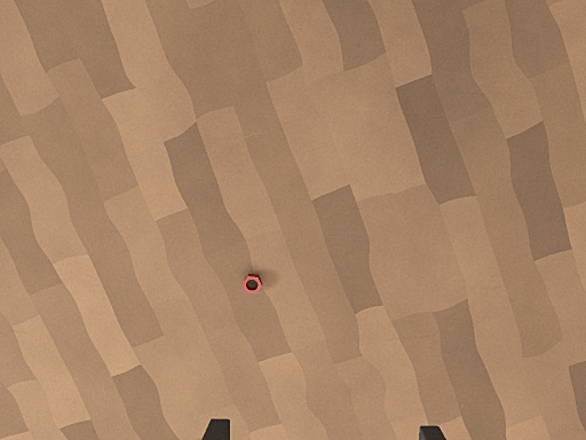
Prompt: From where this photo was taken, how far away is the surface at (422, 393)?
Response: around 30.4 centimetres

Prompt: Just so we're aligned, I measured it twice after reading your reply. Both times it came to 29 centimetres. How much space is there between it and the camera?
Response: 29 centimetres

